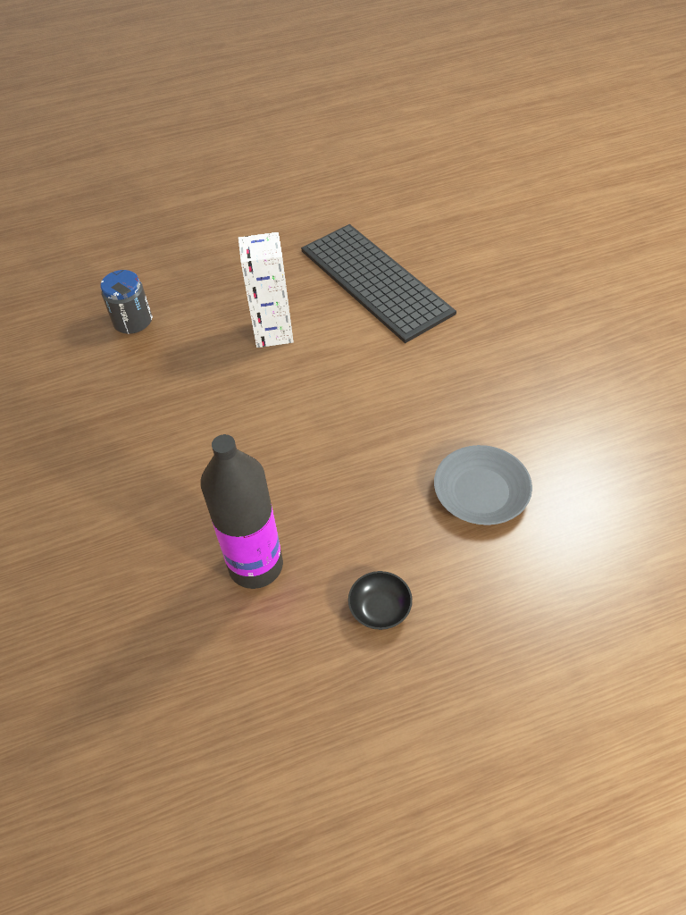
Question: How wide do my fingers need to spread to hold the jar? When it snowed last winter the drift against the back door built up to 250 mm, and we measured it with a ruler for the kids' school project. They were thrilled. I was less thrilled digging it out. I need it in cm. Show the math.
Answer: Depth ≈ 153.5 cm
Endpoints: (106, 308), (145, 295)
Size in pixels = √((145 - 106)² + (308 - 295)²) = 41 px
Focal length ≈ 790 px
Physical size = depth · size in pixels / focal length = 153.5 · 41 / 790 = 8.0 cm
